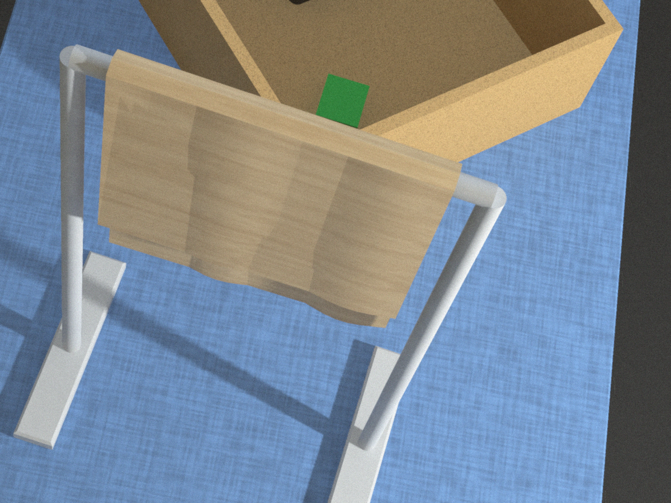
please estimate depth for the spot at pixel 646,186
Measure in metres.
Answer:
2.24
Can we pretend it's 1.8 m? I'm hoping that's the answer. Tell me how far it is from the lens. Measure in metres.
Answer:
2.24
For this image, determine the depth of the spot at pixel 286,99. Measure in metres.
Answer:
1.3
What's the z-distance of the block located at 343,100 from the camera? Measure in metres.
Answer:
1.28
